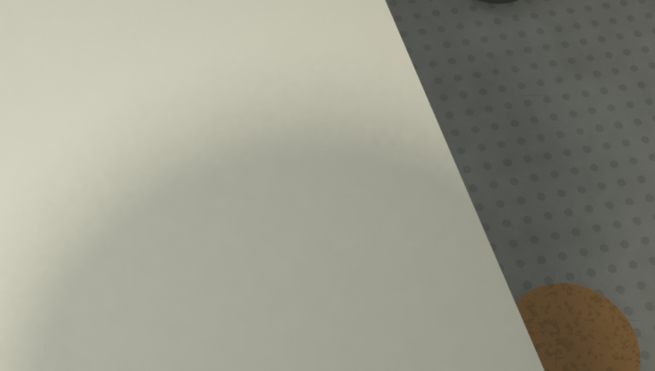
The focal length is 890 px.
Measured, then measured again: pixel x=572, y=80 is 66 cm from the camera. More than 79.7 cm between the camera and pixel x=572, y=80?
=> No
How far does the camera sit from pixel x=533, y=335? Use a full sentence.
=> Pixel x=533, y=335 sits 56.3 cm from the camera.
